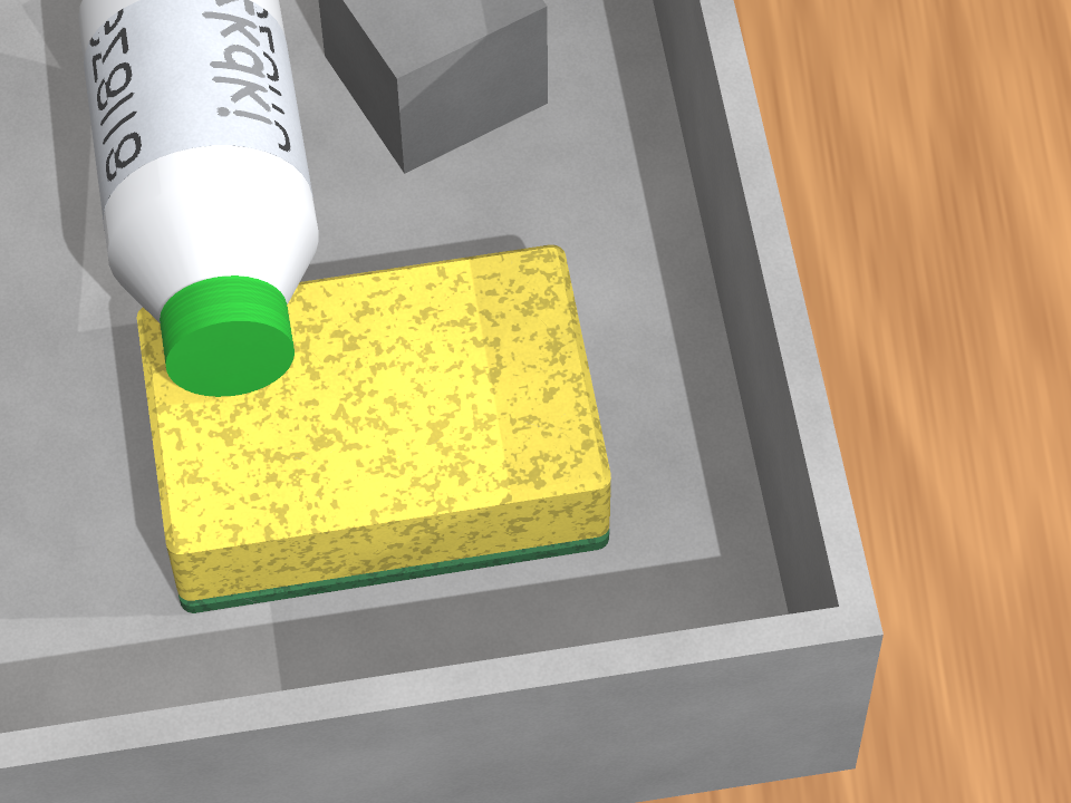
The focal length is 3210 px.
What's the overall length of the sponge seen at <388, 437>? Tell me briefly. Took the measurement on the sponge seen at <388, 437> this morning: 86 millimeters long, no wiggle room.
The span of the sponge seen at <388, 437> along its longest direction is 86 millimeters.
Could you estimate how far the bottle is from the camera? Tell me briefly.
The z-distance from the camera to the bottle is 611 millimeters.
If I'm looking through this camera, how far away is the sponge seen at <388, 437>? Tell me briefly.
Measured from the camera, the sponge seen at <388, 437> is 621 millimeters away.
